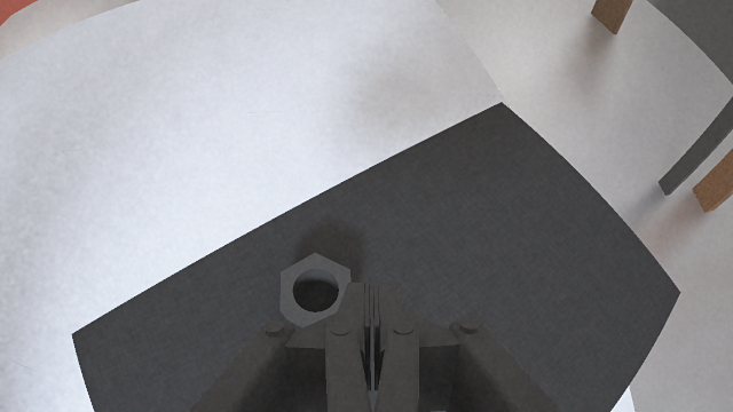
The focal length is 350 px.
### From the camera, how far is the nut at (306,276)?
192 mm.

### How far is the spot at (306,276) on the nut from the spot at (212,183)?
109 mm.

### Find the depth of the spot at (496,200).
241 mm.

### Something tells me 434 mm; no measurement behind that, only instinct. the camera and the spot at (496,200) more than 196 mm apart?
Yep.

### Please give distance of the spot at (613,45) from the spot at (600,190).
1606 mm.

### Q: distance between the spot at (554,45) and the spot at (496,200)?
2049 mm.

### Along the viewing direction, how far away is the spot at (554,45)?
1716 mm.

